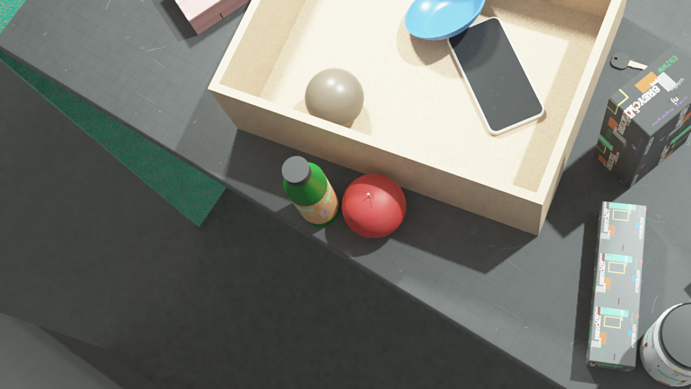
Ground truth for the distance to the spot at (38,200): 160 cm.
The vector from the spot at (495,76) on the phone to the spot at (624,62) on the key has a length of 11 cm.
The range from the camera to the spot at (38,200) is 160 cm.
